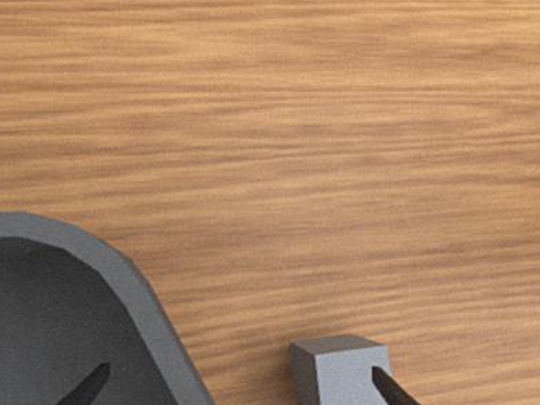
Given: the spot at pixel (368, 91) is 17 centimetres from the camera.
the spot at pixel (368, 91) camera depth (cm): 17
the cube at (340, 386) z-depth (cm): 12
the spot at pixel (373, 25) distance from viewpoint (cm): 18
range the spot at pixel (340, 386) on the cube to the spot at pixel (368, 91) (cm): 11
